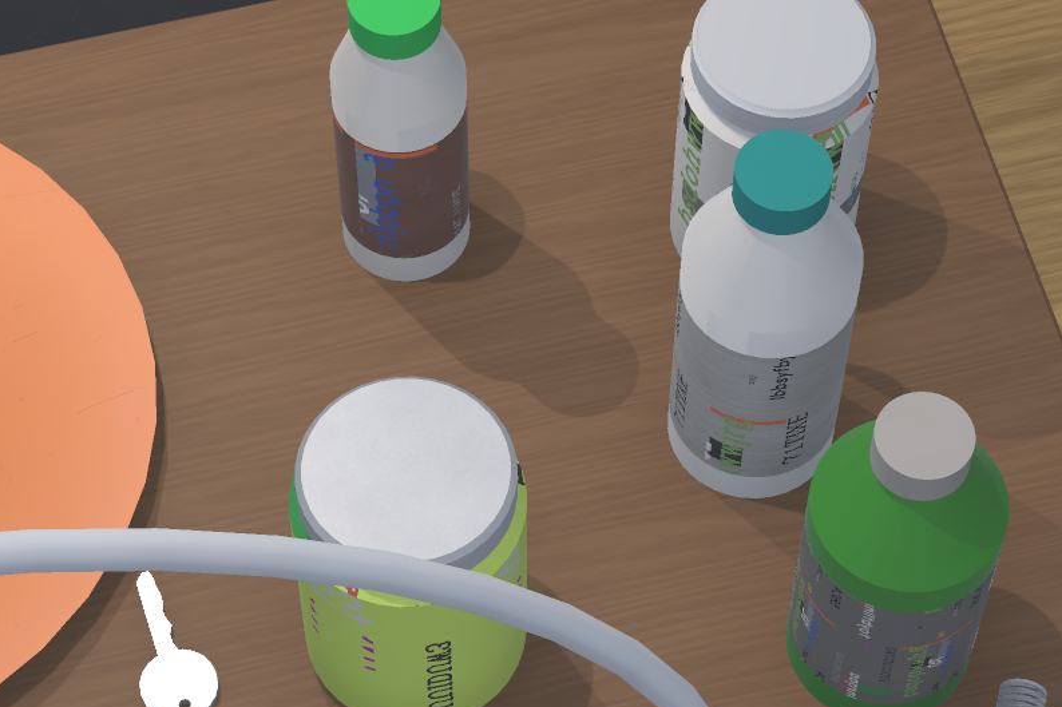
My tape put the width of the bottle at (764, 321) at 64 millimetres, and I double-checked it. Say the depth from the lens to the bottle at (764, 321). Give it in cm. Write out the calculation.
Actual size ≈ 6.4 cm (given)
Edges: (678, 299), (853, 328)
Size in pixels = sqrt((853 - 678)^2 + (328 - 299)^2) = 177 px
Focal length ≈ 3180 px
Distance from the camera = focal length * actual size / size in pixels = 3180 * 6.4 / 177 = 115.0 cm
